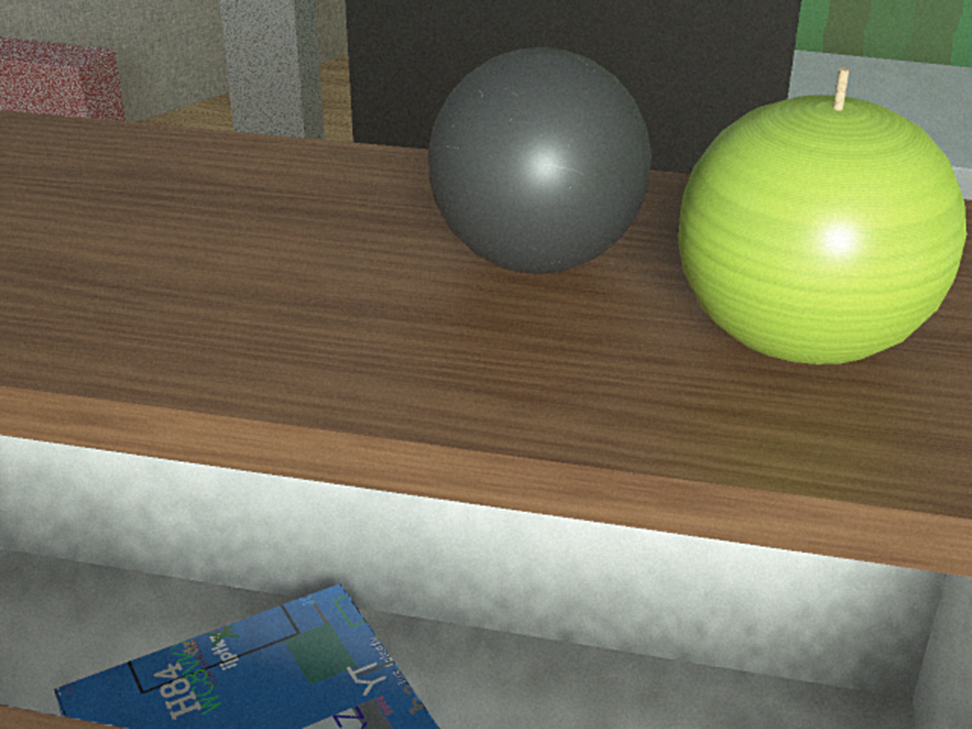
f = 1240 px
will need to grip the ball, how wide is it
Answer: Just about 0.064 m.
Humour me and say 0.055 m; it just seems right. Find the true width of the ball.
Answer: 0.064 m, roughly.
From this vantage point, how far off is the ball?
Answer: Looks like 0.338 m.
